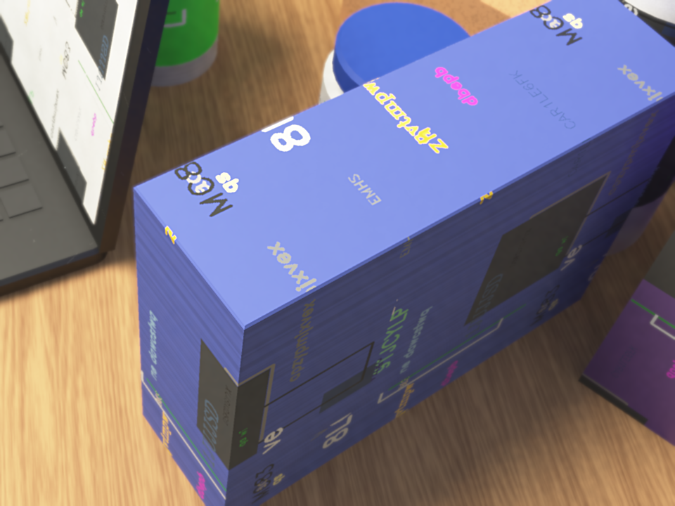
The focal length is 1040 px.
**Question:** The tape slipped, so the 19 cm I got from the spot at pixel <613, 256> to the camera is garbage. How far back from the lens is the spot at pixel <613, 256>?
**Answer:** Measured from the camera, the spot at pixel <613, 256> is 54 cm away.

